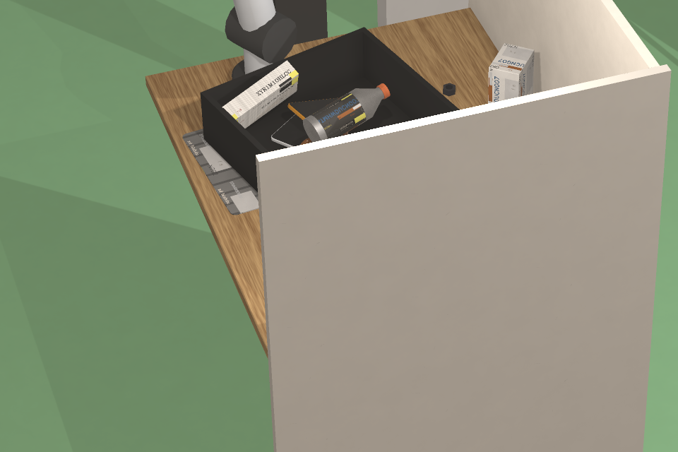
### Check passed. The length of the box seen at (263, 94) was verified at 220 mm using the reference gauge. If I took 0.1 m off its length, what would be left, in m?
0.12 m

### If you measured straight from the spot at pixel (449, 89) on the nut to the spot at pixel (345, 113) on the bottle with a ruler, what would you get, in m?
~0.51 m

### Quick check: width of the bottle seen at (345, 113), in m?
~0.09 m

